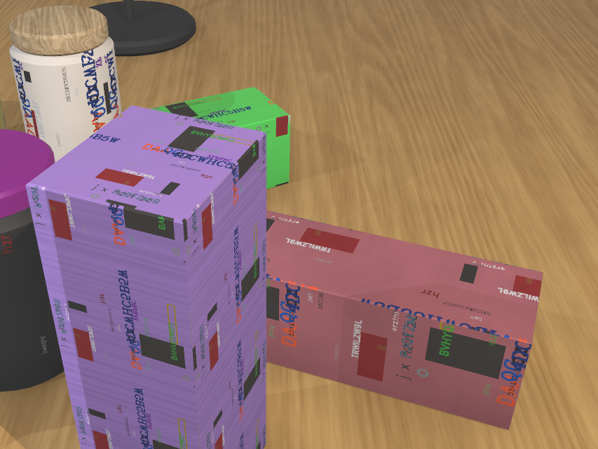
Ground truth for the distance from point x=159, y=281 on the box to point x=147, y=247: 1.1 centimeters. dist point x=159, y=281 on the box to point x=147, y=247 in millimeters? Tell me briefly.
That's given as 11mm.

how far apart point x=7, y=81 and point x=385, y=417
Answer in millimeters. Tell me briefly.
Straight line: 433mm.

